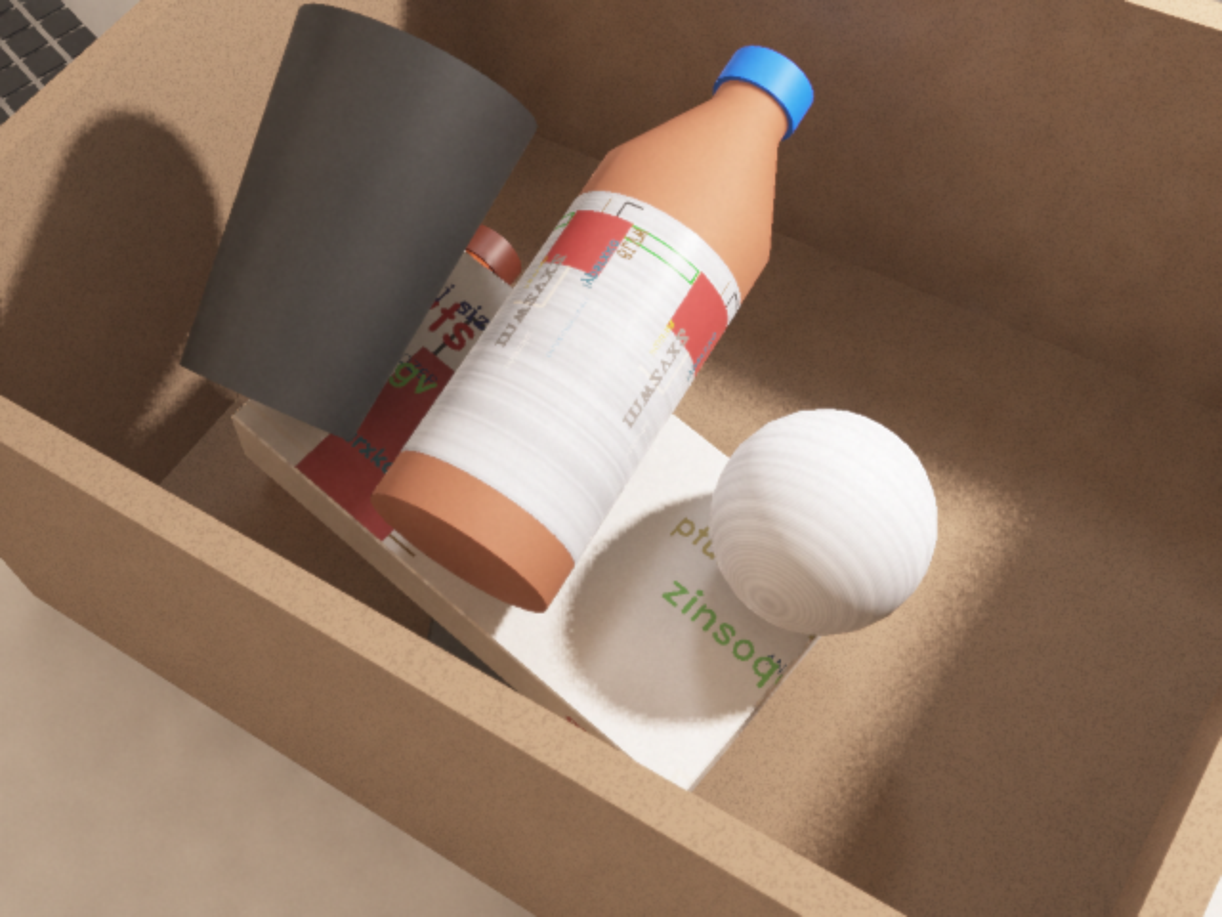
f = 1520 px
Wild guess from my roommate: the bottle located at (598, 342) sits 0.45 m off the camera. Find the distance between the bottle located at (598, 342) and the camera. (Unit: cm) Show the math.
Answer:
Real size ~ 5.9 cm
Endpoints: (533, 260), (700, 367)
Size in the image = sqrt((700 - 533)**2 + (367 - 260)**2) = 198 px
Depth = focal length * real size / size in the image = 1520 * 5.9 / 198 = 45.3 cm
